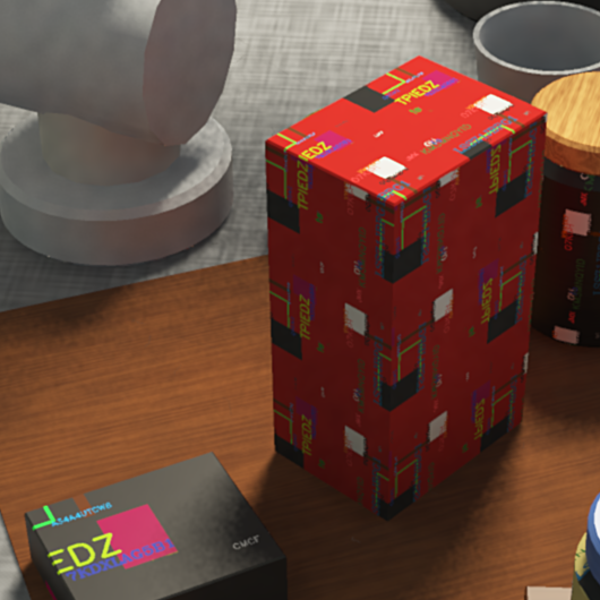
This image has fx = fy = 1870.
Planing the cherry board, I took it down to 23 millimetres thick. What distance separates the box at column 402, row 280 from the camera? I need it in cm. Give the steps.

Actual span ~ 19.3 cm
Edge pixels: (374, 513), (412, 59)
Apparent span = sqrt((412 - 374)**2 + (513 - 59)**2) = 456 px
Depth = focal length * actual span / apparent span = 1870 * 19.3 / 456 = 79.1 cm
